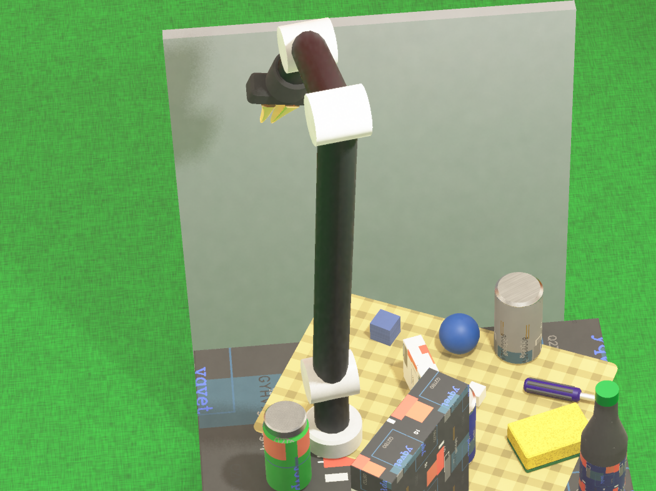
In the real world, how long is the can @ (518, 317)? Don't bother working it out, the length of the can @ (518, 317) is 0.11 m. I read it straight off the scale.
0.11 m.
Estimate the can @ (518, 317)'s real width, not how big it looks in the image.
Around 0.05 m.
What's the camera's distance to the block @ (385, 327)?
Around 3.25 m.
